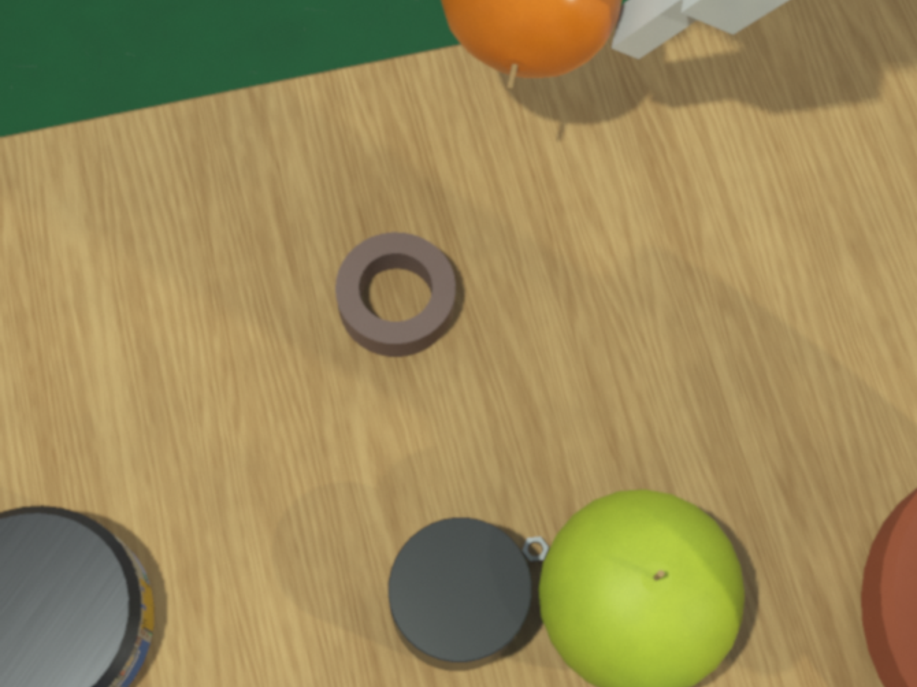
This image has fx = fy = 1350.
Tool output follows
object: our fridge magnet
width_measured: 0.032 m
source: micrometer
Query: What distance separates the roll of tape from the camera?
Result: 0.596 m
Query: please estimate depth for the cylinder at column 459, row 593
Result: 0.523 m
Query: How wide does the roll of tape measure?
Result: 0.051 m
